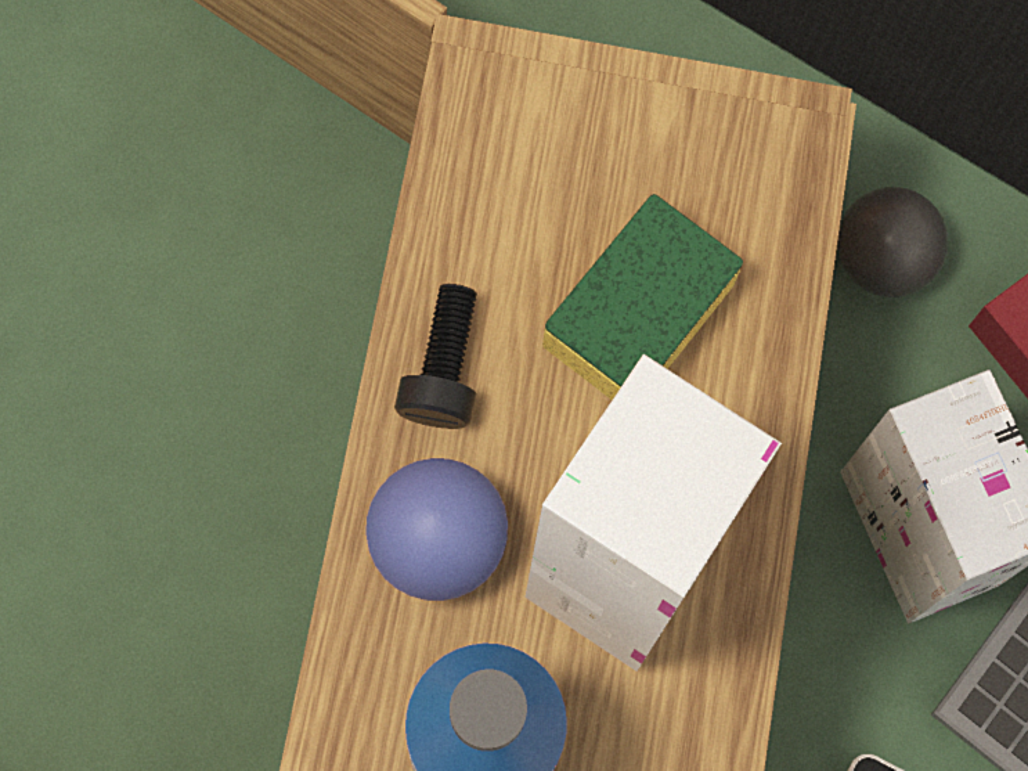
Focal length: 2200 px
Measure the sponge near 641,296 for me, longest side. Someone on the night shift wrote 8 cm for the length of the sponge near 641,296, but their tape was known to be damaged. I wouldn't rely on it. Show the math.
Distance ≈ 107.8 cm
Endpoints: (582, 376), (701, 227)
Apparent size = √((701 - 582)² + (376 - 227)²) = 191 px
True size = distance · apparent size / focal length = 107.8 · 191 / 2200 = 9.4 cm
